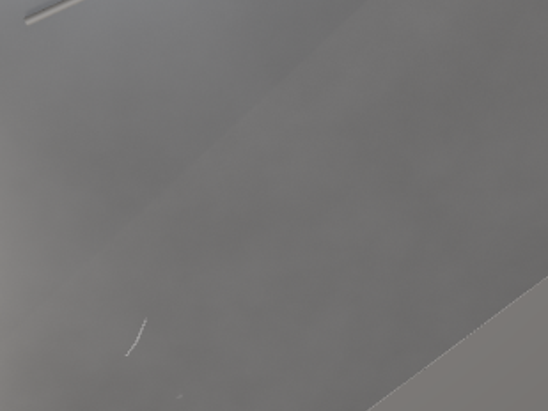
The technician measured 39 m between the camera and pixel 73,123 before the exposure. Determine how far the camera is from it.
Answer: It looks closer to 39 centimeters, so I'd double-check that 39 m.
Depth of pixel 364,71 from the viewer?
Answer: 40 centimeters
